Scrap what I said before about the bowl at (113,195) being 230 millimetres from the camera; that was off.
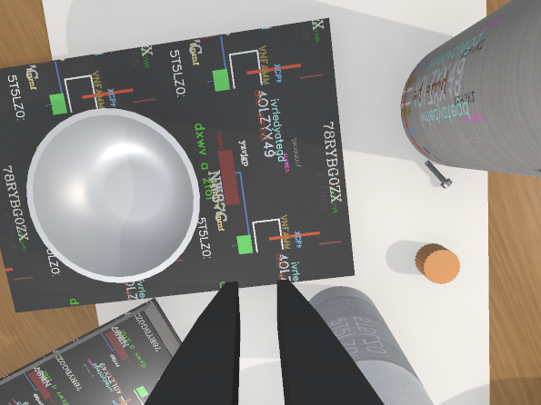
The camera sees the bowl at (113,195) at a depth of 204 millimetres.
